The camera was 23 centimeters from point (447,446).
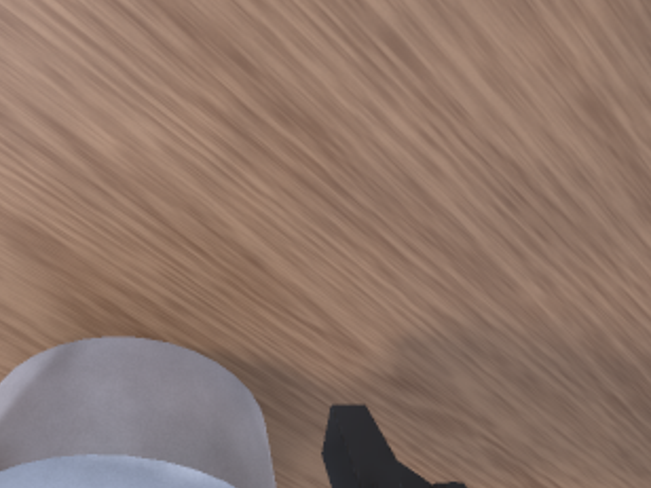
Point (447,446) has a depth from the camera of 23 centimeters.
